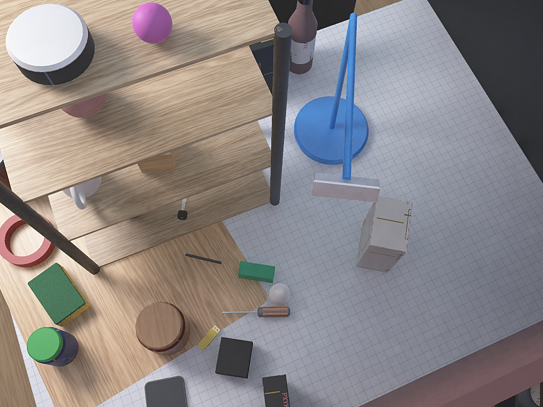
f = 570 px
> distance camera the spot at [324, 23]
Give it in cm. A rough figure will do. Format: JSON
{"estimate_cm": 182}
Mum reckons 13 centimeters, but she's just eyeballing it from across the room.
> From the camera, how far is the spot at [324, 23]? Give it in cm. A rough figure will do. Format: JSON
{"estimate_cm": 182}
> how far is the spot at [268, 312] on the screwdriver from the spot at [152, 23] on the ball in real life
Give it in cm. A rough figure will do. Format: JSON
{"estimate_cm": 63}
